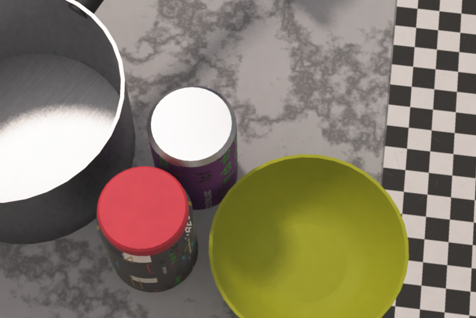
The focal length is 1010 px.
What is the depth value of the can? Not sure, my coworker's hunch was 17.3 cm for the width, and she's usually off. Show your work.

Actual size: about 7.1 cm
Edge pixels: (150, 149), (237, 146)
Apparent size = sqrt((237 - 150)^2 + (149 - 146)^2) = 87 px
Depth = focal length * actual size / apparent size = 1010 * 7.1 / 87 = 82.4 cm
